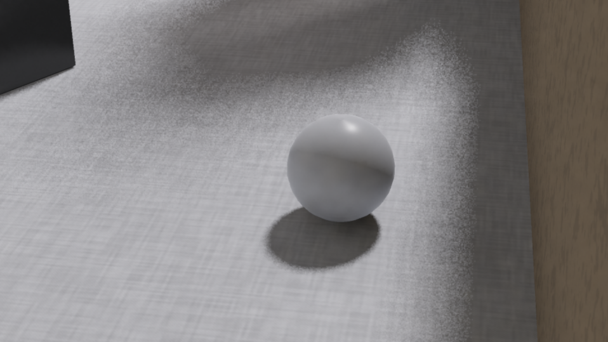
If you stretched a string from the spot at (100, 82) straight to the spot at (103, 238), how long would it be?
It's about 9.6 centimetres.
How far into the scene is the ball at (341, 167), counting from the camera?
About 24 centimetres.
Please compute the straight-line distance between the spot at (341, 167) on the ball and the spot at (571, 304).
About 8.8 centimetres, straight-line.
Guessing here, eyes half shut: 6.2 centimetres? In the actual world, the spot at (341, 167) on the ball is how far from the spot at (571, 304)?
Roughly 8.8 centimetres.
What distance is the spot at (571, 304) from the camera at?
Maybe 16 centimetres.
